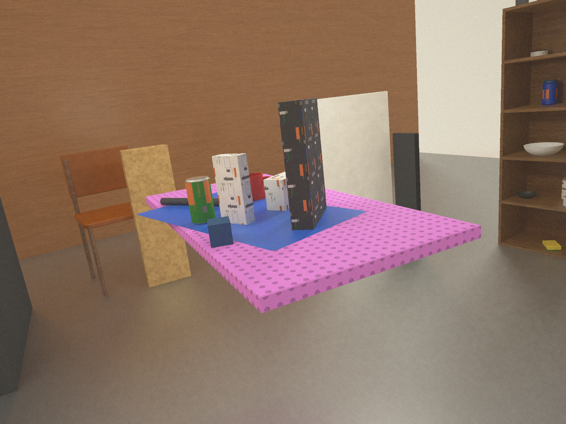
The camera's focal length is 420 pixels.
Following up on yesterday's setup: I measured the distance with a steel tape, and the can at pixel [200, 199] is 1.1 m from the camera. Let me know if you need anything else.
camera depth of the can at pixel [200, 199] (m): 1.1
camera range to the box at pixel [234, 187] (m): 1.056
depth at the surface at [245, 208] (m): 1.059
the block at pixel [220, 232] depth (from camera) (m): 0.918
